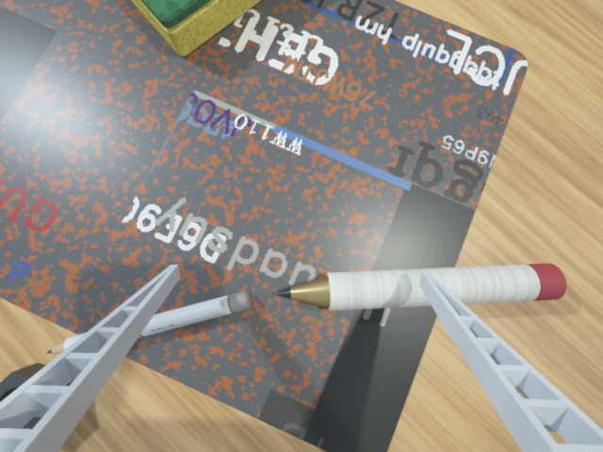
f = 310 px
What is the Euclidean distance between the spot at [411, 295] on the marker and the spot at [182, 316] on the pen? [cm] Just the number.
10.2
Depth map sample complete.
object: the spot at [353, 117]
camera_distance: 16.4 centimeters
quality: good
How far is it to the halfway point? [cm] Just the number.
8.2
